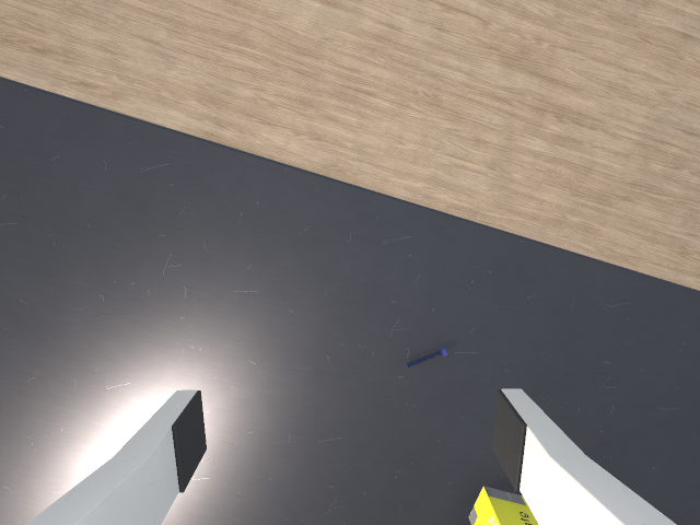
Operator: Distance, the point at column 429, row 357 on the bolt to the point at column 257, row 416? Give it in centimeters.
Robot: 19.9 centimetres.
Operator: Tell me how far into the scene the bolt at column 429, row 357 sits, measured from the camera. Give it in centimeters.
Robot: 37.5 centimetres.
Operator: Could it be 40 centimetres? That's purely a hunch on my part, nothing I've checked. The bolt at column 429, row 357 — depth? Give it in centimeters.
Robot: 37.5 centimetres.
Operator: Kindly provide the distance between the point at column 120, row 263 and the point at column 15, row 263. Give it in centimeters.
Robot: 10.4 centimetres.
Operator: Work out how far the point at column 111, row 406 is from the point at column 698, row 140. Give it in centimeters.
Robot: 134.4 centimetres.
